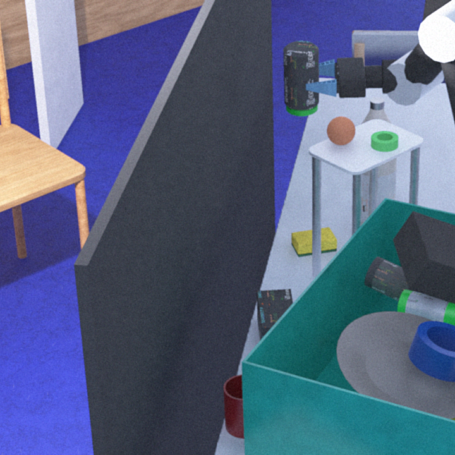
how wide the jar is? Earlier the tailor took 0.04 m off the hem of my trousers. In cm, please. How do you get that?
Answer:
Distance from the camera ≈ 315.0 cm
Endpoints: (284, 78), (318, 78)
Size in pixels = 318 - 284 = 34 px
Focal length ≈ 1420 px
True size = distance from the camera * size in pixels / focal length = 315.0 * 34 / 1420 = 7.5 cm
